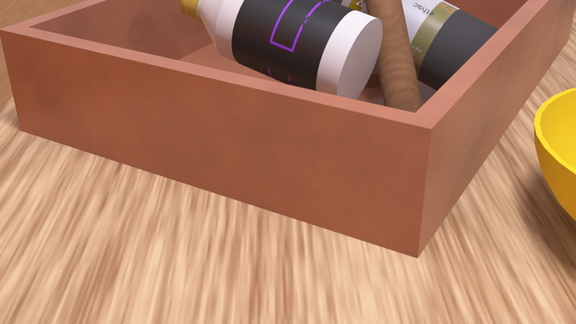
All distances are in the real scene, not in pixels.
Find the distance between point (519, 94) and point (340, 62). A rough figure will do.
0.16 metres
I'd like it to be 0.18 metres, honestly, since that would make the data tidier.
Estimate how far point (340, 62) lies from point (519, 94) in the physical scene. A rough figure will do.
0.16 metres
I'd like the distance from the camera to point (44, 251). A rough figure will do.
0.36 metres
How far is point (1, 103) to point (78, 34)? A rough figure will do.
2.06 metres
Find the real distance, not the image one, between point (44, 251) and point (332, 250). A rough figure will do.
0.15 metres
